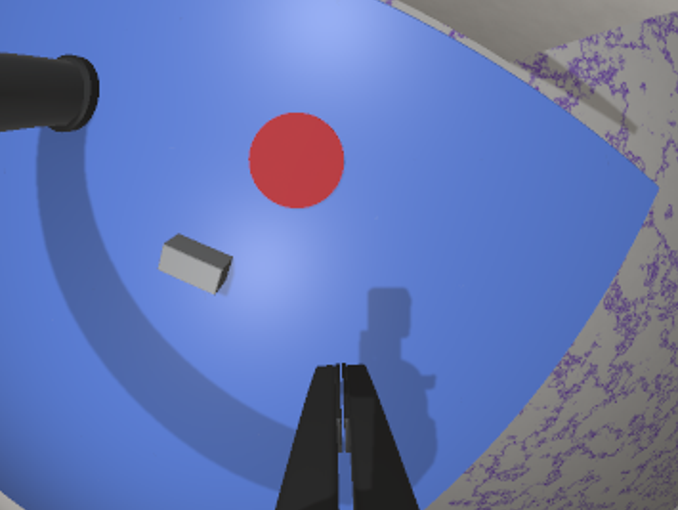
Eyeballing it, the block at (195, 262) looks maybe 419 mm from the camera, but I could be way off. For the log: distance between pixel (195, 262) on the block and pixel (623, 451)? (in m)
2.733

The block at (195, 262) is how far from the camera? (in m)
0.36

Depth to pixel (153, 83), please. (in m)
0.338

